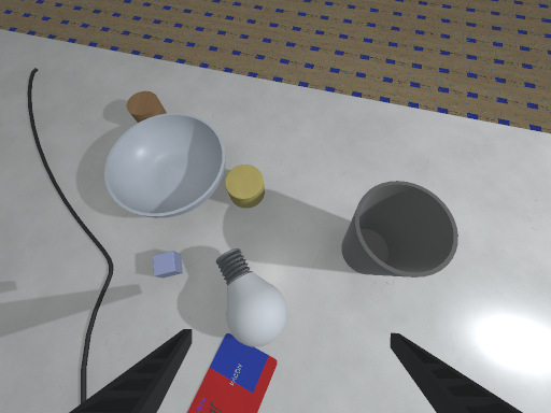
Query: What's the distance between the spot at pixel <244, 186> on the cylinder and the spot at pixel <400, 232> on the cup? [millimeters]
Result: 159 millimetres
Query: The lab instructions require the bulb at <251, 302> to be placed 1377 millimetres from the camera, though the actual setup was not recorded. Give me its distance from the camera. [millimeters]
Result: Roughly 191 millimetres.
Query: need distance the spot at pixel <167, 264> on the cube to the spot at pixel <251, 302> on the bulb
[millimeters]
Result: Somewhere around 97 millimetres.
